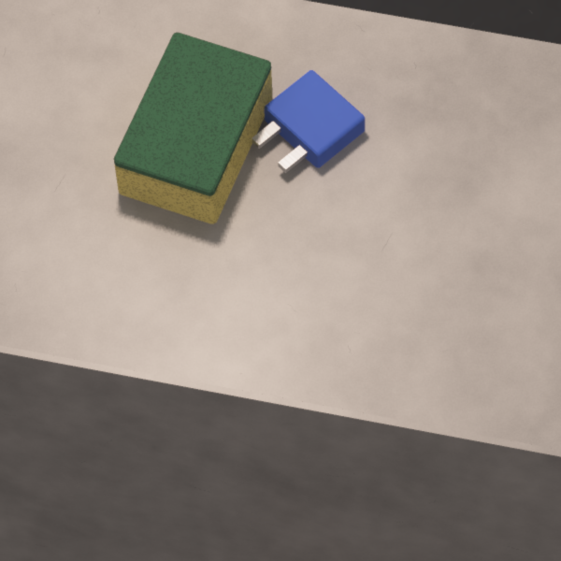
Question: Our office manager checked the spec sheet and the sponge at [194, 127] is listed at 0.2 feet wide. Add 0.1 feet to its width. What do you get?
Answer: 0.3 feet

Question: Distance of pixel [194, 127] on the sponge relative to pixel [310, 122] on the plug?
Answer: 0.2 feet

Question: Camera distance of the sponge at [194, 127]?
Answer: 4.7 feet

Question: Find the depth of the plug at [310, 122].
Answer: 4.8 feet

